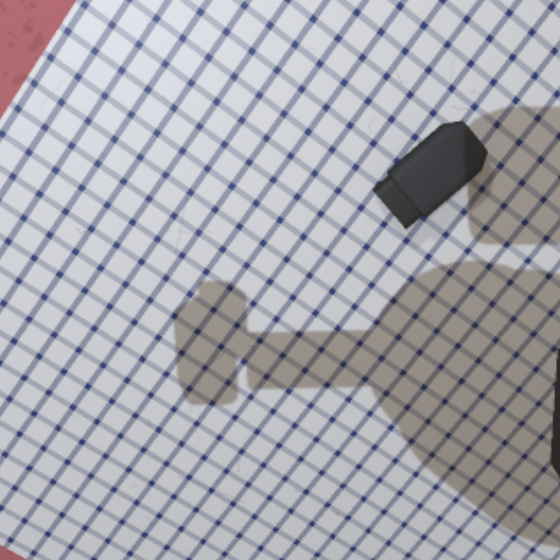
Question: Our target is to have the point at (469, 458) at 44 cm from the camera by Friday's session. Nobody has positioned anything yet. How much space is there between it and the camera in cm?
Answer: 28.3 cm

